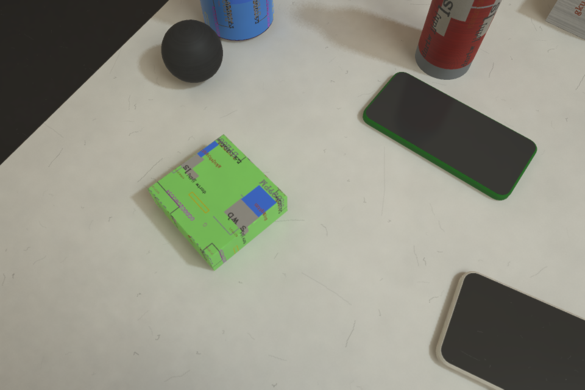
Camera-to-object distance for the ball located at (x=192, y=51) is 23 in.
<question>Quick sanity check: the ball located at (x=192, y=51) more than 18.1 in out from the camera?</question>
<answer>Yes</answer>
